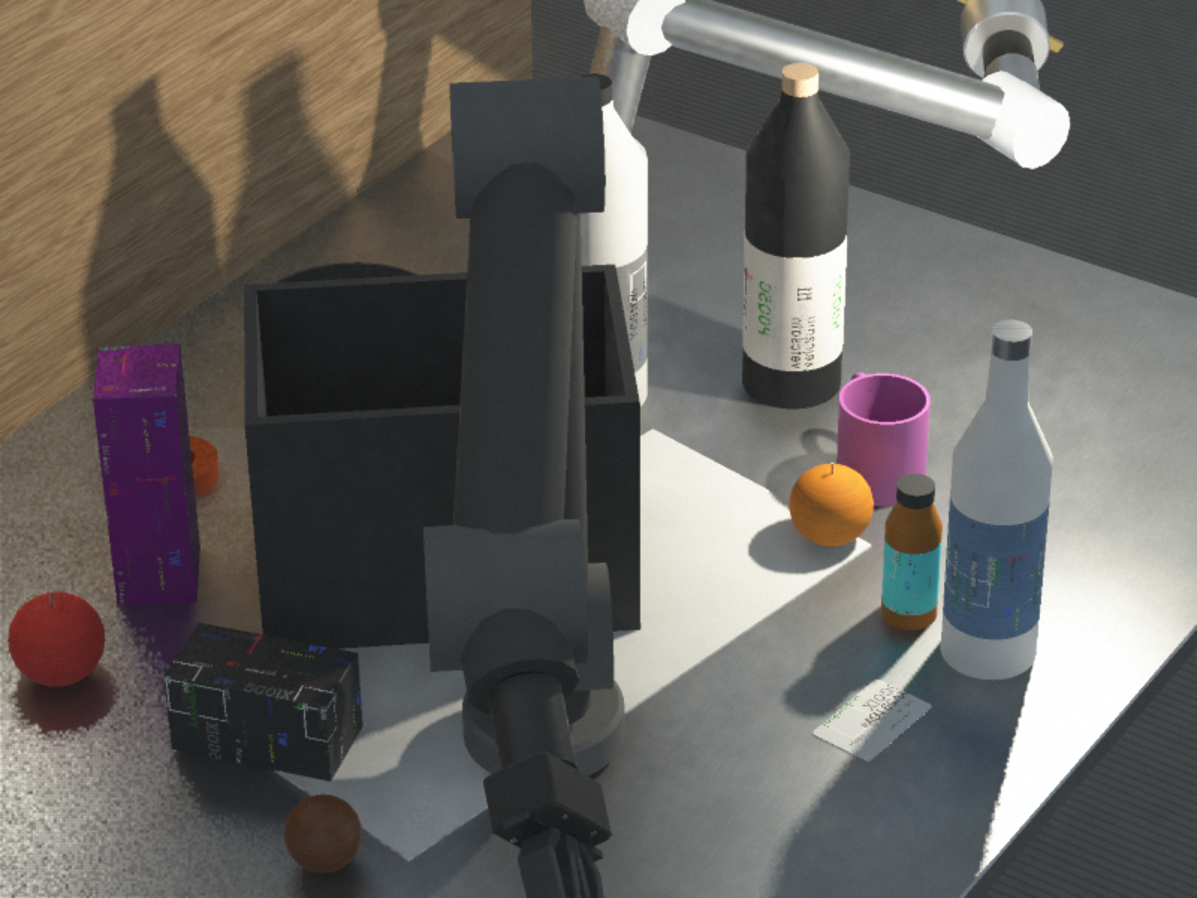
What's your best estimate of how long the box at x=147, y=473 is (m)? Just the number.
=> 0.21
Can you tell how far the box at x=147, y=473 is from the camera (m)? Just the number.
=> 2.6
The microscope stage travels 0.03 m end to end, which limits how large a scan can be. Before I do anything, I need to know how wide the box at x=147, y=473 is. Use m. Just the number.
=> 0.07
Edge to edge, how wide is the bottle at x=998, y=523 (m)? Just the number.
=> 0.07
